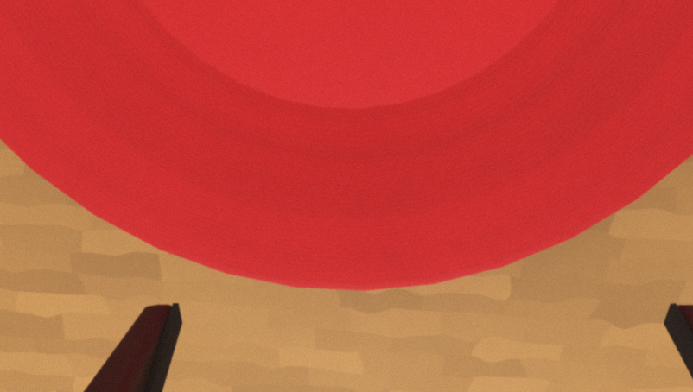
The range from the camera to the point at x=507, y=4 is 171 millimeters.
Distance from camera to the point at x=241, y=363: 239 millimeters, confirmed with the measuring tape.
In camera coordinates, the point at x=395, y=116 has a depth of 193 millimeters.
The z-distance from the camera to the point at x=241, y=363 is 239 millimeters.
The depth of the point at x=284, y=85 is 191 millimeters.
